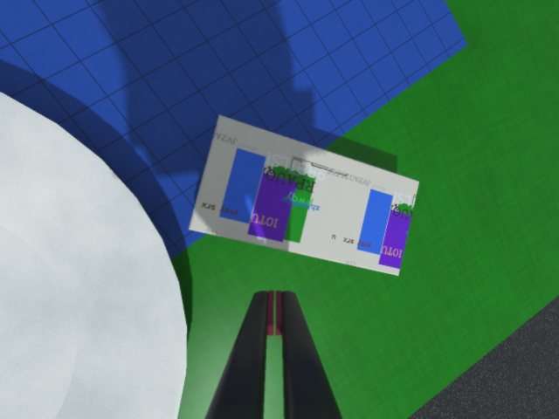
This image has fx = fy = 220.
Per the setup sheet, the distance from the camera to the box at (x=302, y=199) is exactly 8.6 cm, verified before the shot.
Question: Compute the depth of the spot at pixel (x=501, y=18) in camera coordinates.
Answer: That's 12.5 cm.

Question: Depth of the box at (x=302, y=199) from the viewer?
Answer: It's 8.6 cm, as stated.

